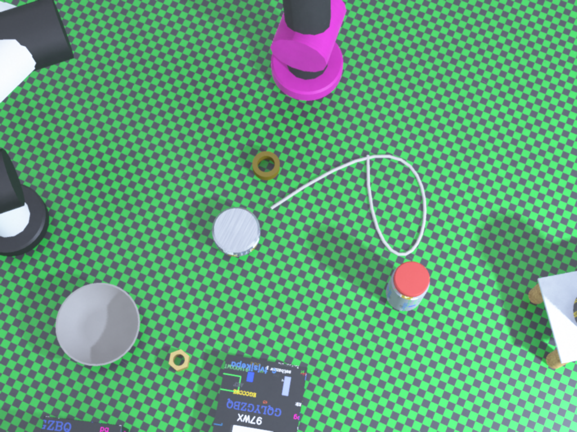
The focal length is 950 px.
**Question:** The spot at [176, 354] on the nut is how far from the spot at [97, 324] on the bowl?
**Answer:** 0.5 feet.

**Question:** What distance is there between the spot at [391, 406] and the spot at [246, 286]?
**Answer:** 1.1 feet.

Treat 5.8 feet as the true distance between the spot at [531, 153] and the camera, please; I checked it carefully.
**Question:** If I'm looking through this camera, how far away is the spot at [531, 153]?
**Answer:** 5.8 feet.

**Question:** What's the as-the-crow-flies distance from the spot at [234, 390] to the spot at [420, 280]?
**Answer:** 1.2 feet.

